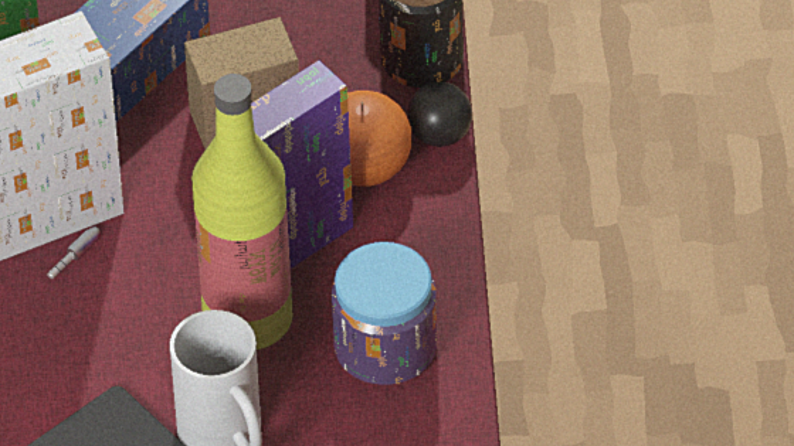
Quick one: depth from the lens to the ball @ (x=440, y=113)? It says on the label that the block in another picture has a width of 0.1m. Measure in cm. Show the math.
Actual size ≈ 5.5 cm
Opposite edges: (407, 114), (471, 114)
Size in the image = 471 - 407 = 64 px
Focal length ≈ 5420 px
Depth = focal length * actual size / size in the image = 5420 * 5.5 / 64 = 465.8 cm
